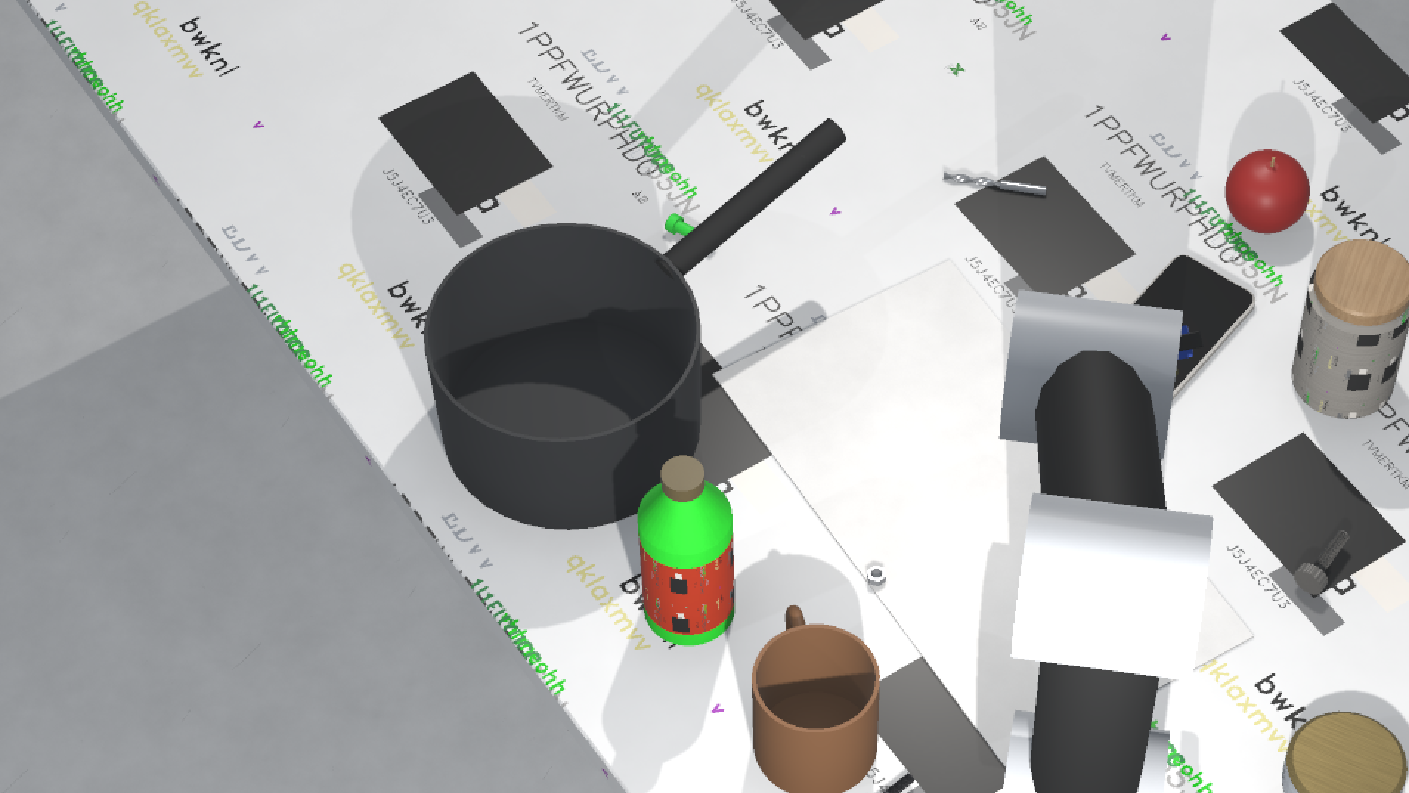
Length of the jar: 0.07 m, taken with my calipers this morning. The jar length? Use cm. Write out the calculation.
Actual size = 7.0 cm (given)
No estimate is needed, so the answer is 7.0 cm.
